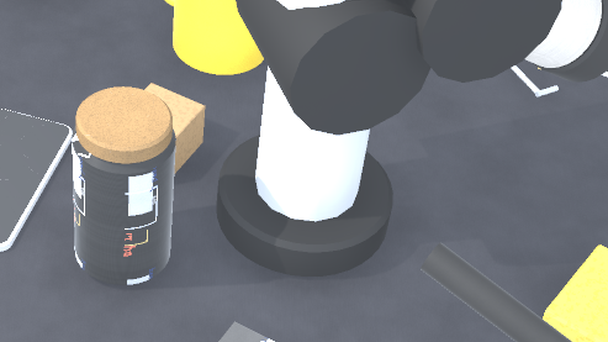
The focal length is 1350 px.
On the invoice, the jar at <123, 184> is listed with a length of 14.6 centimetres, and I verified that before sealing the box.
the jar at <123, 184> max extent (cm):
14.6
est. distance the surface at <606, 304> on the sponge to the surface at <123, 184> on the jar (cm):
36.3
